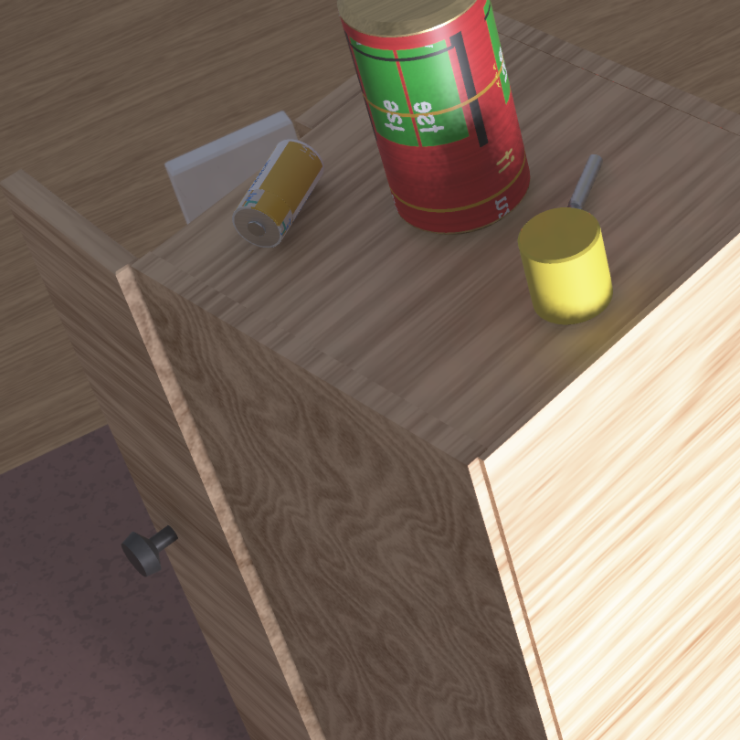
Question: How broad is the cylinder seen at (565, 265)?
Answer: 3.6 cm

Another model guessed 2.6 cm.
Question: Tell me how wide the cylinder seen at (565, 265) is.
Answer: 3.6 cm

